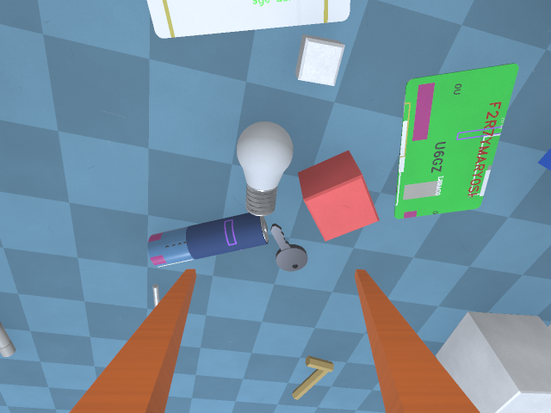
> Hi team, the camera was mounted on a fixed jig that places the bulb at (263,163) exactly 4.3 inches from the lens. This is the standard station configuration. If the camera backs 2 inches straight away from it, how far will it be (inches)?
6.3 inches
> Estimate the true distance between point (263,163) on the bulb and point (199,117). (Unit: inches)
1.3 inches
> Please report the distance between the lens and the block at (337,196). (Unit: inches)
4.6 inches
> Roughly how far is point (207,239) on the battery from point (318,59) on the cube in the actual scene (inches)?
3.3 inches
